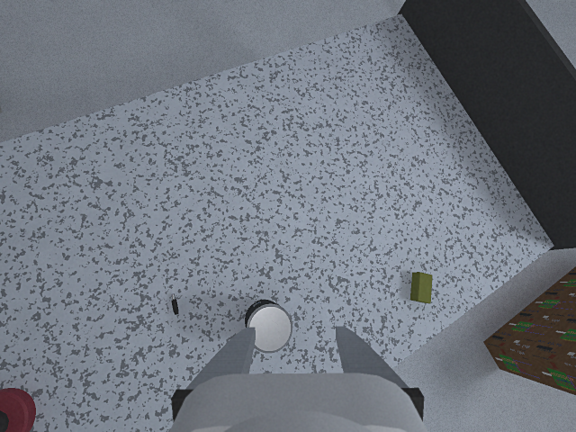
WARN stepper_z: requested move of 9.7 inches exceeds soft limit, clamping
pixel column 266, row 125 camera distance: 24.9 inches
